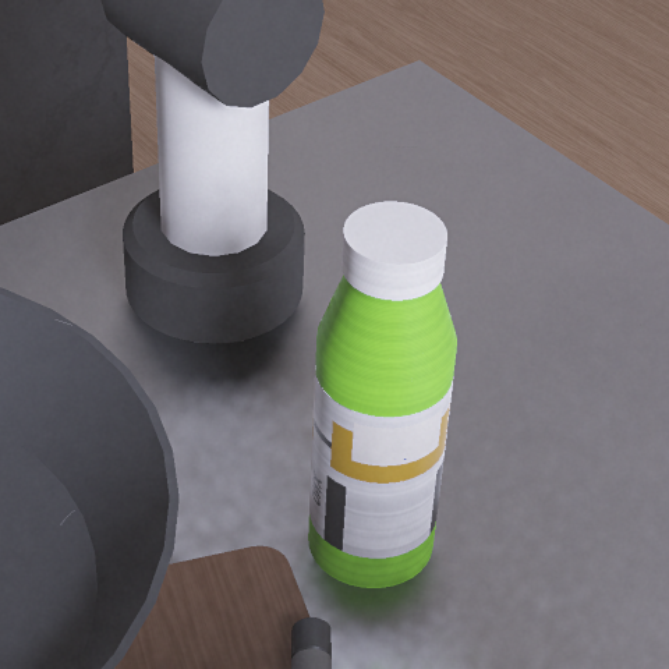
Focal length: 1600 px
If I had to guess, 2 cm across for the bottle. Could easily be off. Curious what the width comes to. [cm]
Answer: Around 4.2 centimeters across.
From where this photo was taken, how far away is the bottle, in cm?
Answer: That's 47.4 centimeters.
